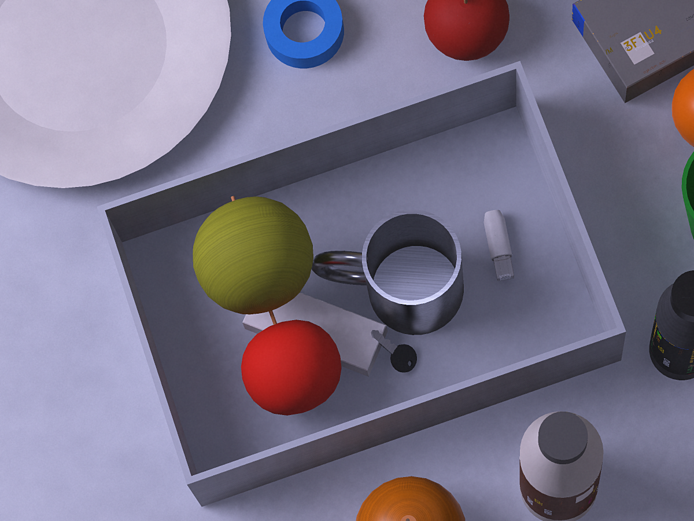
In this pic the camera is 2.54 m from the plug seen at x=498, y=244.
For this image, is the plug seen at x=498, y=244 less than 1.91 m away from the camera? No.
